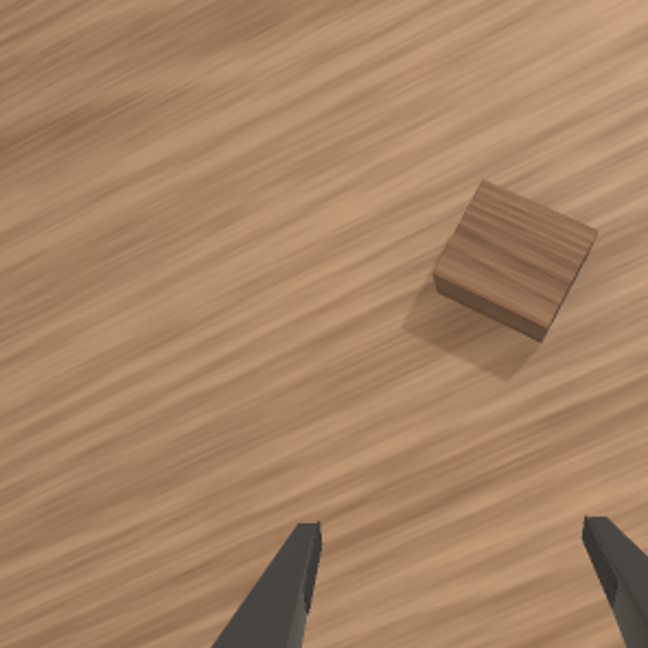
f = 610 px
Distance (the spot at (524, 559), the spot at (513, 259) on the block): 12.9cm
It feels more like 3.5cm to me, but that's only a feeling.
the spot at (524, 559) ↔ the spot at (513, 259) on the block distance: 12.9cm
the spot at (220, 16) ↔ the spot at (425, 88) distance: 11.5cm
